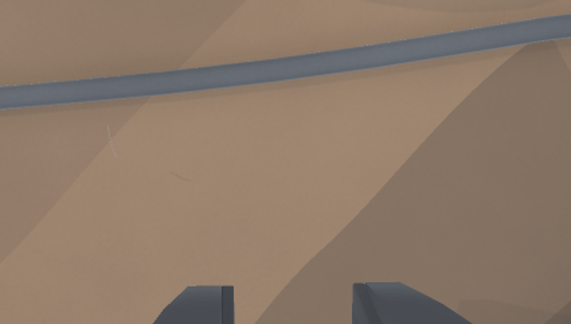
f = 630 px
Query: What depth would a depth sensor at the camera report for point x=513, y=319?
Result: The depth is 157 millimeters.
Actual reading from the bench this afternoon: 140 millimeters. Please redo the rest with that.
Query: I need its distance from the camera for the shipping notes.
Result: From what you told me, 140 millimeters.
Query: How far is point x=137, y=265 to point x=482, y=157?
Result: Straight line: 73 millimeters.
